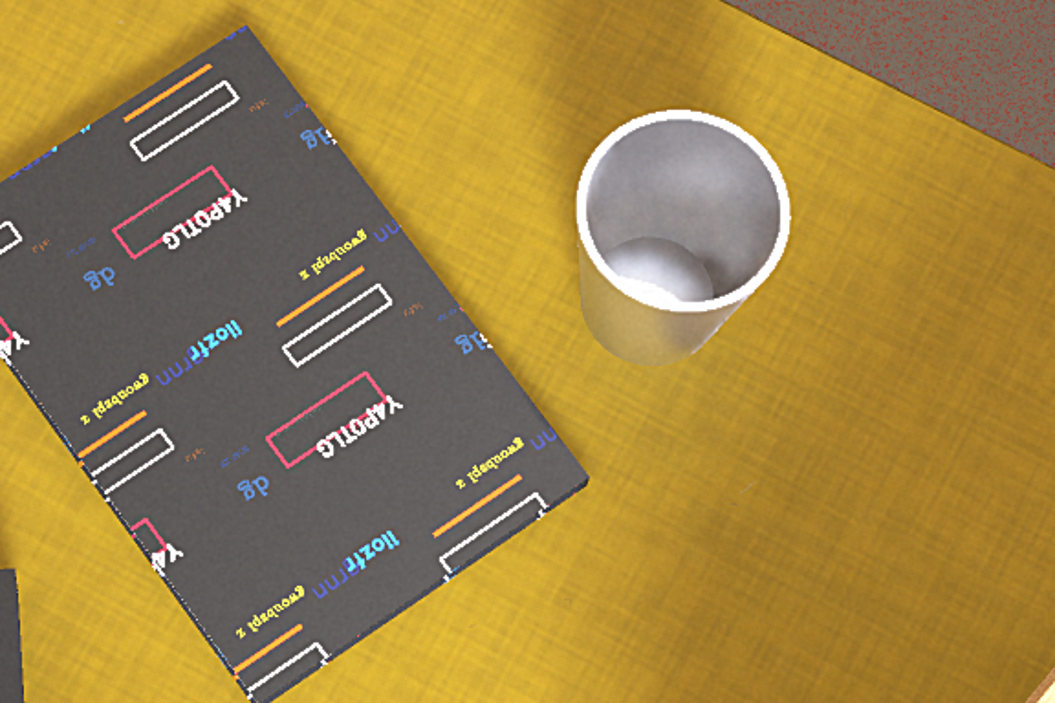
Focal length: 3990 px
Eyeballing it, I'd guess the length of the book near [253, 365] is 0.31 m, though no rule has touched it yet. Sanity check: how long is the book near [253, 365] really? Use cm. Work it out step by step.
Depth: about 148.9 cm
Opposite edges: (86, 129), (425, 596)
Size in pixels = sqrt((425 - 86)^2 + (596 - 129)^2) = 577 px
True size = depth * size in pixels / focal length = 148.9 * 577 / 3990 = 21.5 cm
